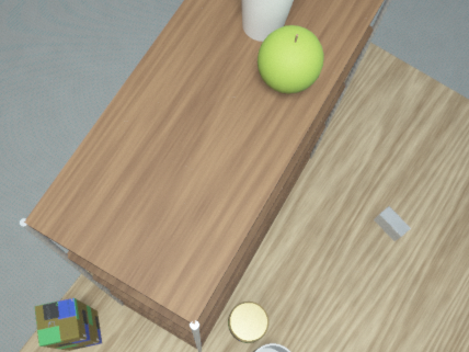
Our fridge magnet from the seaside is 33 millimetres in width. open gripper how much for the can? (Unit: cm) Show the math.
Depth ≈ 107.0 cm
Endpoints: (228, 322), (267, 322)
Size in the image = 267 - 228 = 39 px
Focal length ≈ 510 px
Actual size = depth * size in the image / focal length = 107.0 * 39 / 510 = 8.2 cm
